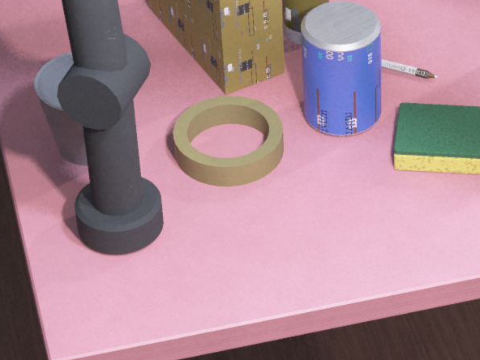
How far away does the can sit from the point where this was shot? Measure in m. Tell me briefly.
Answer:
Somewhere near 2.03 metres.
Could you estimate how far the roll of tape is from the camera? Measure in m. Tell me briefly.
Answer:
Roughly 2.01 metres from the viewpoint.
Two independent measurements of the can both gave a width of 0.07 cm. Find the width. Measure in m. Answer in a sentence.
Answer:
About 0.07 metres, going by the photo. Is 0.07 cm a typo?
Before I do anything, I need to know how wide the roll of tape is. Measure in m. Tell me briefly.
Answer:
roughly 0.1 metres
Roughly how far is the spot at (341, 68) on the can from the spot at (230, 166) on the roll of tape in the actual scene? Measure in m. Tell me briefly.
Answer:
Around 0.14 metres, point to point.
